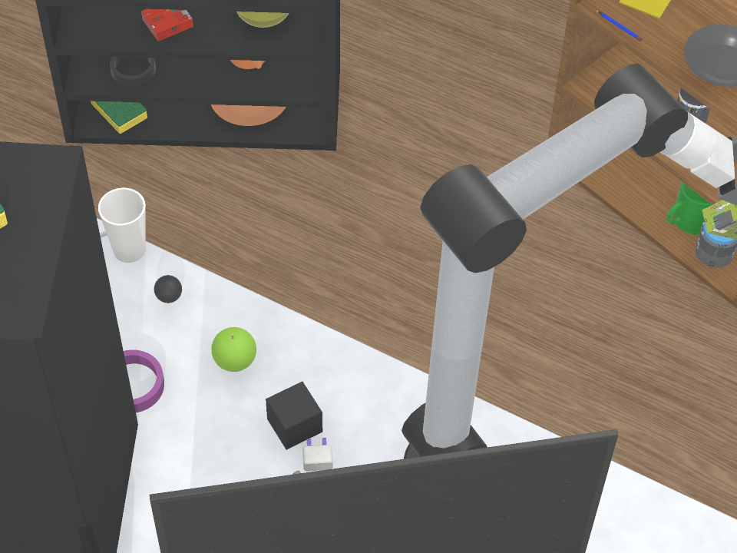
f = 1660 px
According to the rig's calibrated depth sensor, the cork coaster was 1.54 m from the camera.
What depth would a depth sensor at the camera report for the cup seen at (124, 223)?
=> about 2.58 m
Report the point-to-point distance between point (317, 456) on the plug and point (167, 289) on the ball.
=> about 0.36 m
